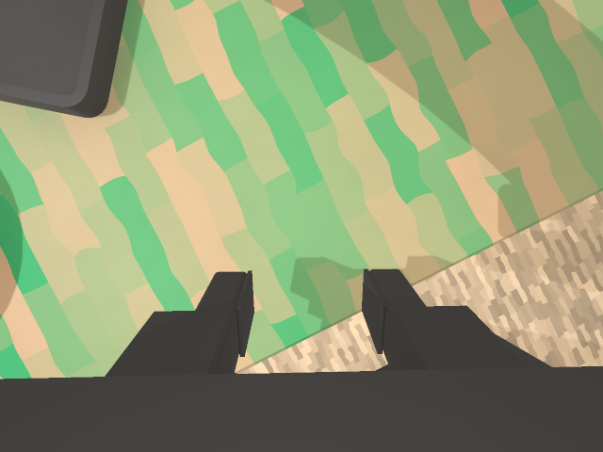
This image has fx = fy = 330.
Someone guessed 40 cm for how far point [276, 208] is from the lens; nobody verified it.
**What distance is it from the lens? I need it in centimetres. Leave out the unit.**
18.3

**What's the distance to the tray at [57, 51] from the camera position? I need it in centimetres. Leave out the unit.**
18

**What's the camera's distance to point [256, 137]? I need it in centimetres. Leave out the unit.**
18.3

